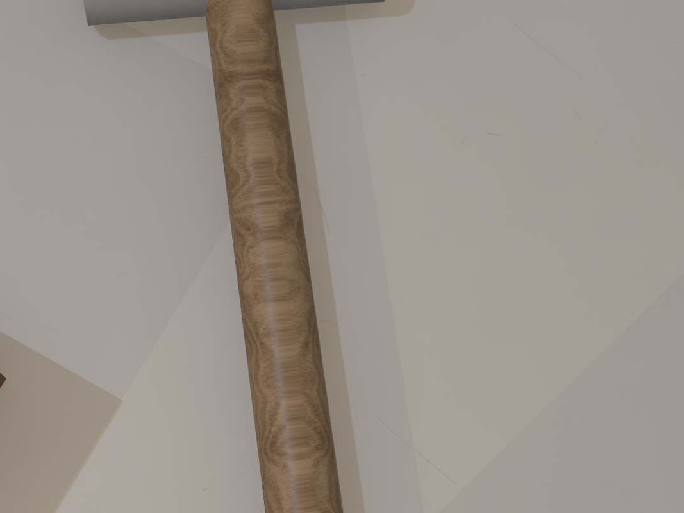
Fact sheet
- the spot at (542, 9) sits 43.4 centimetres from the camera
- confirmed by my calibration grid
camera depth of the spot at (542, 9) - 43.4 centimetres
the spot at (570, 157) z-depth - 41.8 centimetres
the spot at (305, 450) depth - 35.2 centimetres
